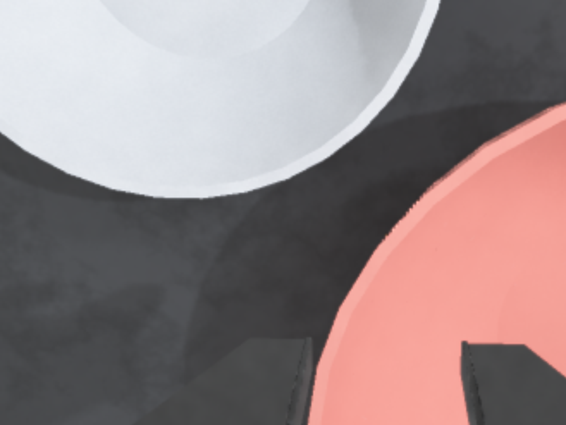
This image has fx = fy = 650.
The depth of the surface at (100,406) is 24.3 cm.
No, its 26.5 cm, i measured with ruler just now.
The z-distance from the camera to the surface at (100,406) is 26.5 cm.
